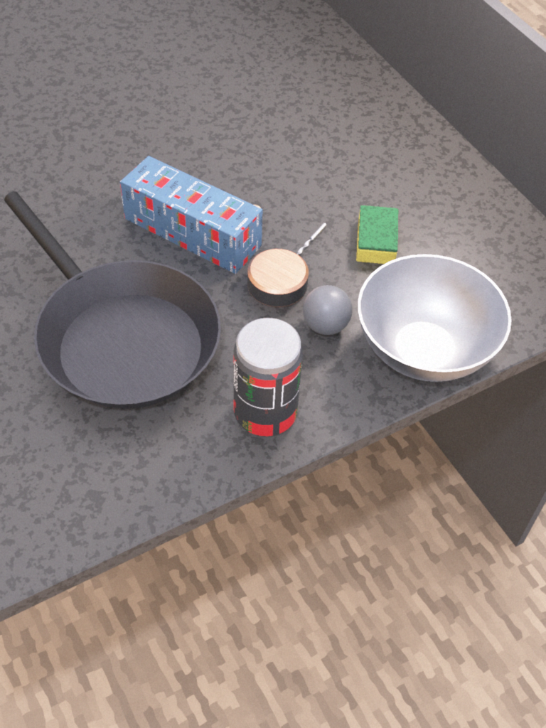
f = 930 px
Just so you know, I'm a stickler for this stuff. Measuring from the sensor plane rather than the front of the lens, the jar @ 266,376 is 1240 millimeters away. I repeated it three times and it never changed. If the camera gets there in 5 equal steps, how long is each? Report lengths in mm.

248 millimeters

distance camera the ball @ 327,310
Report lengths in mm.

1417 millimeters

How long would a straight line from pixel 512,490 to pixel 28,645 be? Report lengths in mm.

1129 millimeters

